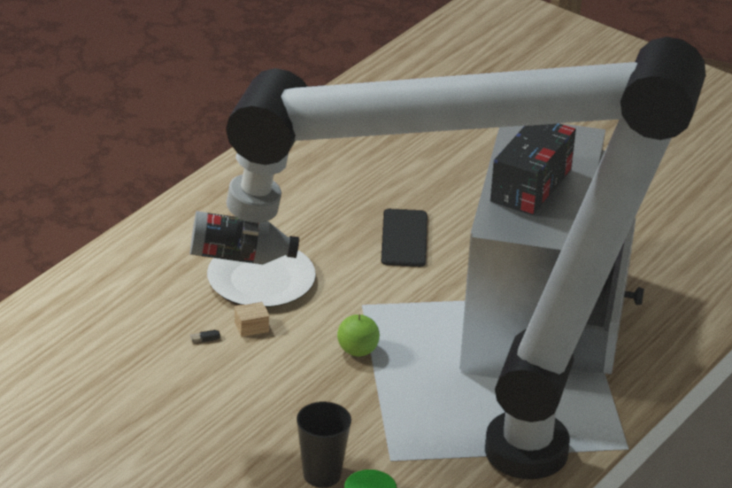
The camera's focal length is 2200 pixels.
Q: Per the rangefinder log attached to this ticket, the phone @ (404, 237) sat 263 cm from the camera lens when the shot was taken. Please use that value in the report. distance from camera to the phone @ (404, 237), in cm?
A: 263 cm
